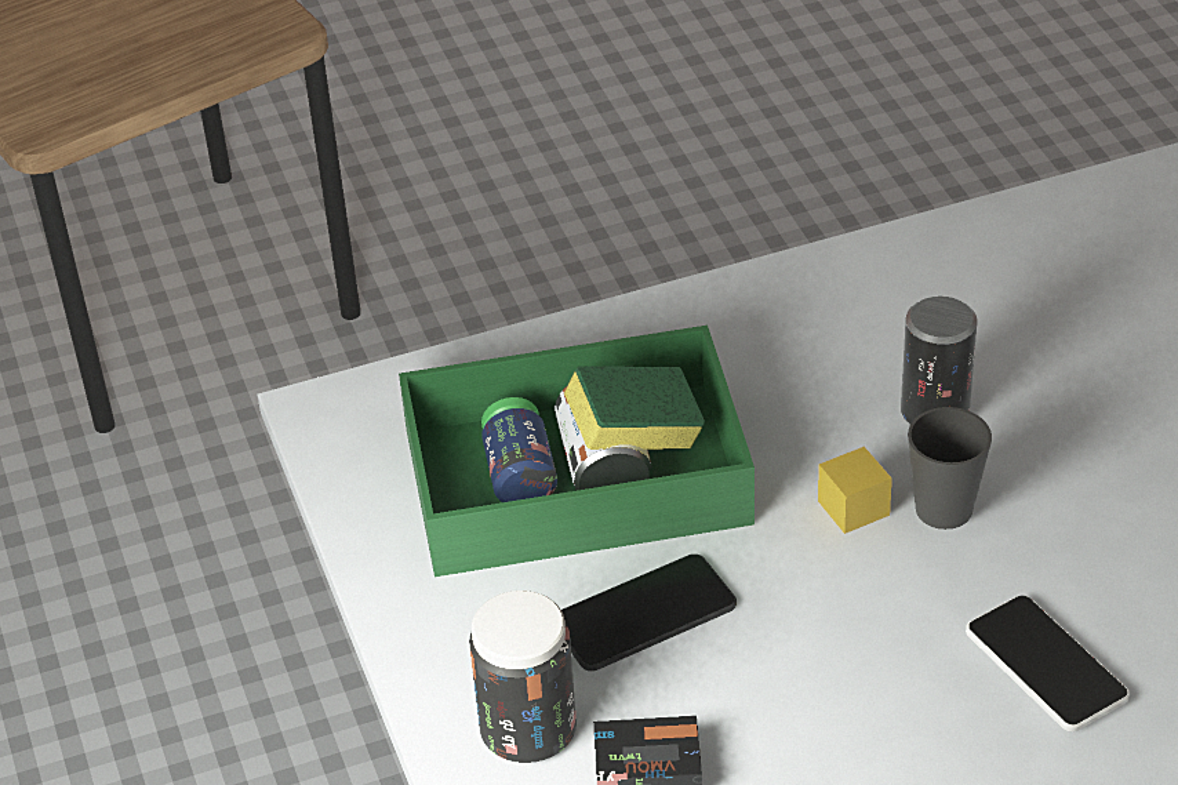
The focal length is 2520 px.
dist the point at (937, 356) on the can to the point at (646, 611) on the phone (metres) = 0.37
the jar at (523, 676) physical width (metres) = 0.08
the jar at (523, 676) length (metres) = 0.15
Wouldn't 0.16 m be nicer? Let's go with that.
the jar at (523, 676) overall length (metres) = 0.15
